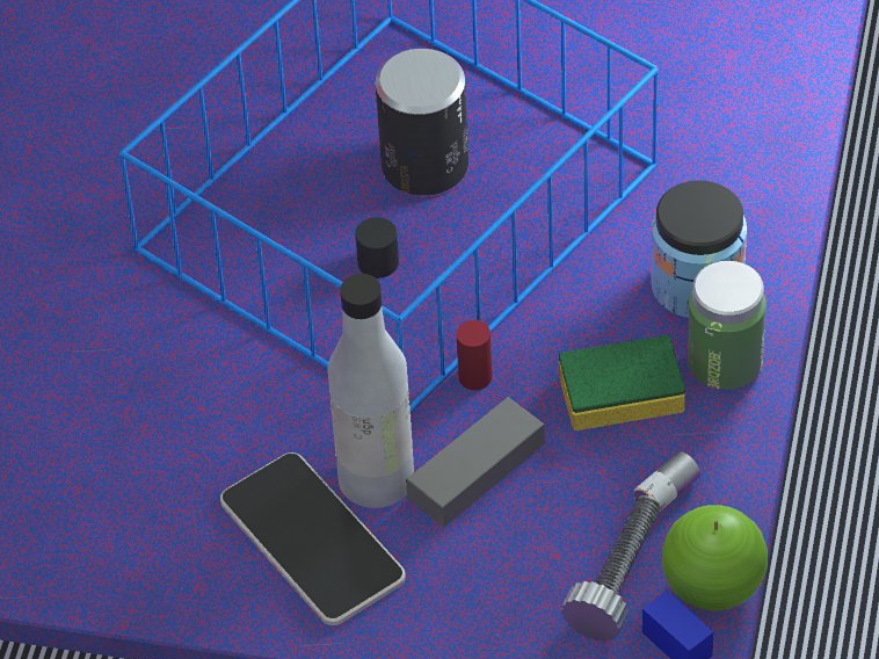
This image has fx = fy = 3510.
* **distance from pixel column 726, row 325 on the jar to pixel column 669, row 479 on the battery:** 0.4 feet
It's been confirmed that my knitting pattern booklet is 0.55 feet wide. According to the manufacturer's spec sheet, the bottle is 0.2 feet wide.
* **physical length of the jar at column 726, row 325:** 0.4 feet
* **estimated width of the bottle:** 0.2 feet
